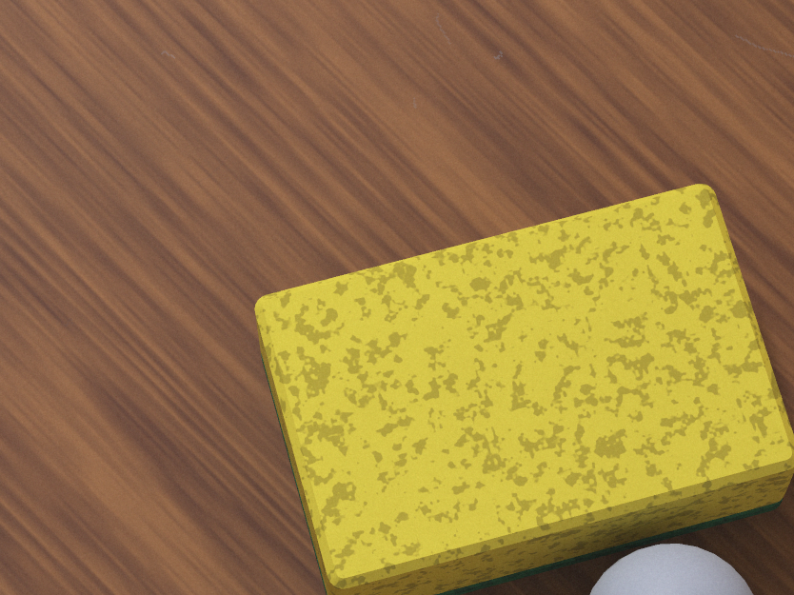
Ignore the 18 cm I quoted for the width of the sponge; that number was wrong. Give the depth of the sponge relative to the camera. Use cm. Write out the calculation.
True size ~ 8.2 cm
Edge pixels: (485, 238), (573, 564)
Size in pixels = sqrt((573 - 485)**2 + (564 - 238)**2) = 338 px
Focal length ~ 3180 px
Depth = focal length * true size / size in pixels = 3180 * 8.2 / 338 = 77.1 cm
